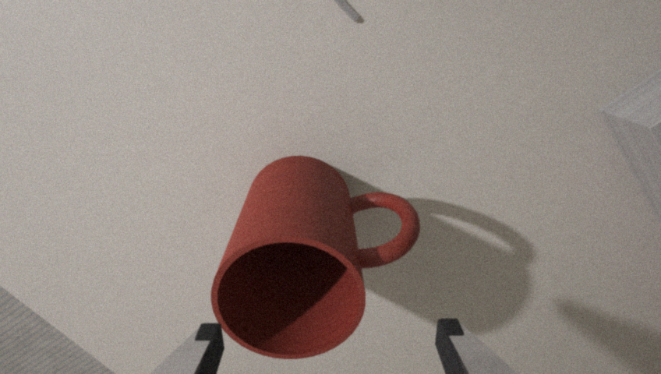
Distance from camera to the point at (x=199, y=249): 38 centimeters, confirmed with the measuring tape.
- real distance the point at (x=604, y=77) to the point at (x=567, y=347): 30 centimeters
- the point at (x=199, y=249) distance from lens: 38 centimeters
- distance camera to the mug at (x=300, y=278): 33 centimeters
